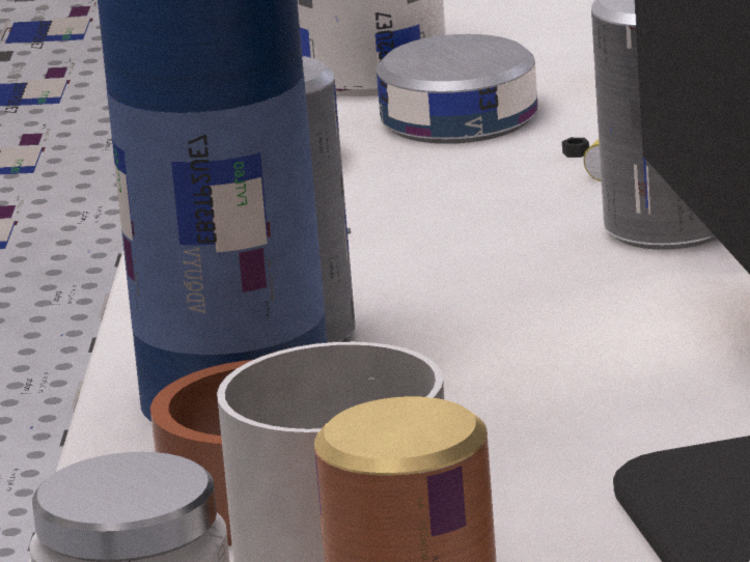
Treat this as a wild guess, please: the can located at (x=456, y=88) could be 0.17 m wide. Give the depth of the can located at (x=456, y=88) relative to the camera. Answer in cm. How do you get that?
True span ≈ 8.3 cm
Opposite edges: (379, 93), (535, 83)
Span in pixels = √((535 - 379)² + (93 - 83)²) = 156 px
Focal length ≈ 4300 px
Distance from the camera = focal length × true span / span in pixels = 4300 × 8.3 / 156 = 228.8 cm
